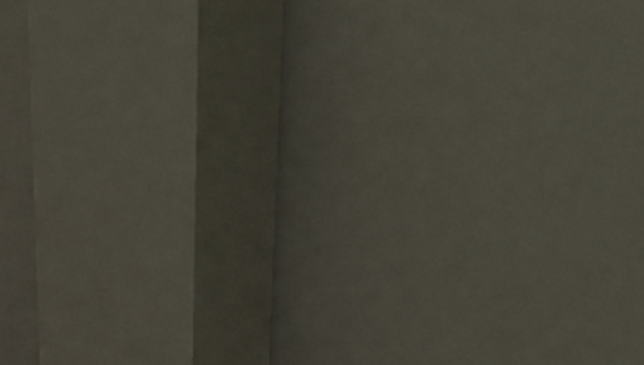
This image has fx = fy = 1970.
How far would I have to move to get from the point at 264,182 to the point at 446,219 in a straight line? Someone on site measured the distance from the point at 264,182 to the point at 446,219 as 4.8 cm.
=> 4.8 cm.
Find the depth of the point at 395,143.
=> Approximately 40.5 cm.
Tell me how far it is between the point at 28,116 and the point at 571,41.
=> Approximately 18.1 cm.
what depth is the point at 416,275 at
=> Approximately 41.5 cm.
